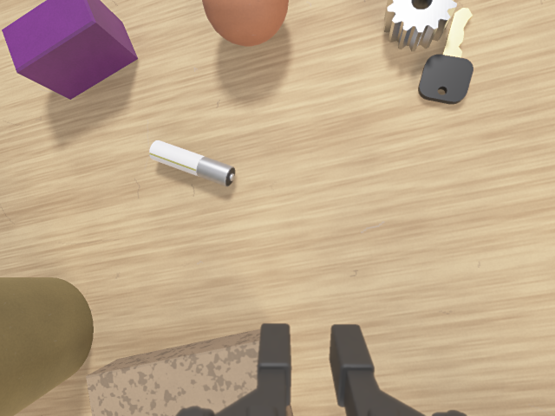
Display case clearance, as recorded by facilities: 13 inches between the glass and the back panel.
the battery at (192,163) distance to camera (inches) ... 6.5
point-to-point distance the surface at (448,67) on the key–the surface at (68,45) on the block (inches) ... 6.9
